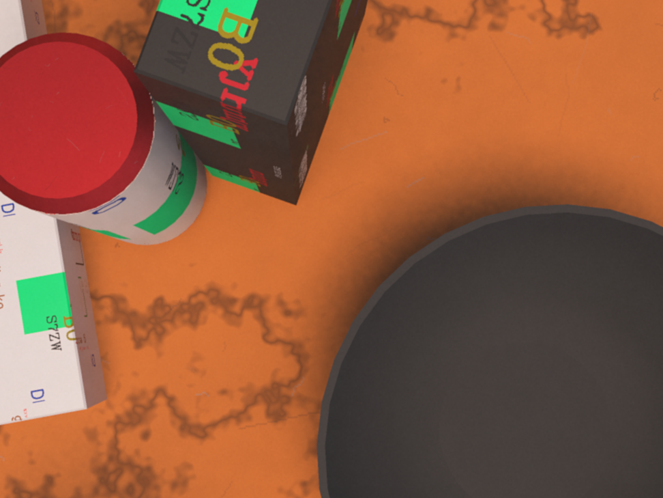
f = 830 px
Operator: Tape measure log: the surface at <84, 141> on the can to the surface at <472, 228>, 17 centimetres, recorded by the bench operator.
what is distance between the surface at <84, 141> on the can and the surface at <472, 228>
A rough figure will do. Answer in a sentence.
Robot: The direct distance between the surface at <84, 141> on the can and the surface at <472, 228> works out to 17 centimetres.
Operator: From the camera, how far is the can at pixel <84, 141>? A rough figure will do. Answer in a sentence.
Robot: Along the camera's viewing axis, the can at pixel <84, 141> is 27 centimetres out.
